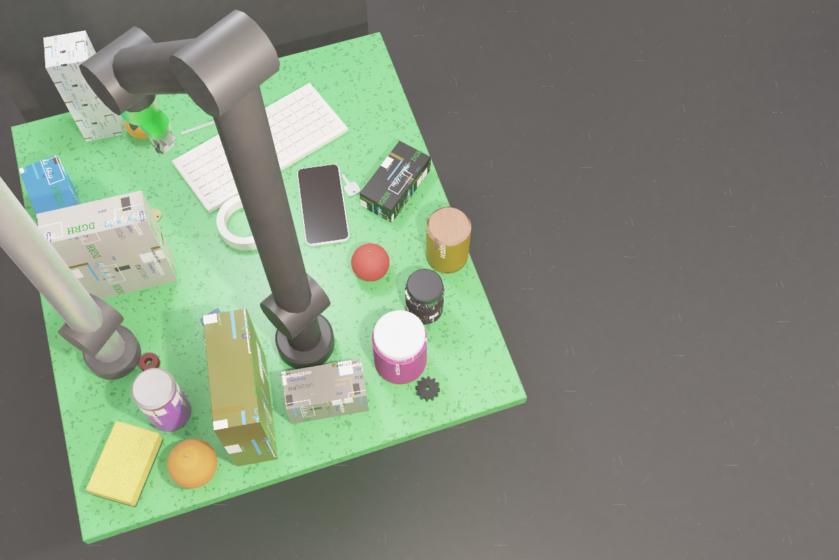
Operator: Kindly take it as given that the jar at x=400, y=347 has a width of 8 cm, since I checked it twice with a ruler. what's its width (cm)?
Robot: 8 cm
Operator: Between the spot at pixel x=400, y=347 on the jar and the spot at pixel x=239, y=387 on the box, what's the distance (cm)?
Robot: 25 cm
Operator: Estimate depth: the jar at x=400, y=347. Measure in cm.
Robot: 141 cm
